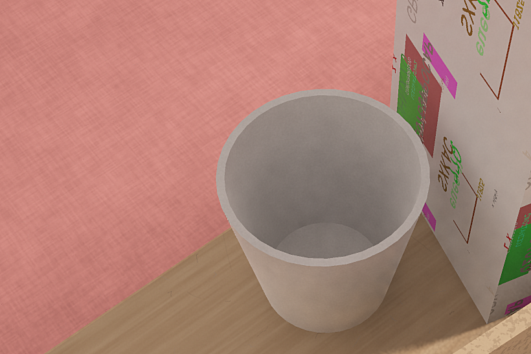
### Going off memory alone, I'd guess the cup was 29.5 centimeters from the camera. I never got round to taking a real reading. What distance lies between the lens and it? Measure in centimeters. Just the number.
41.2

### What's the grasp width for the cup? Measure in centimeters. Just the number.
7.3

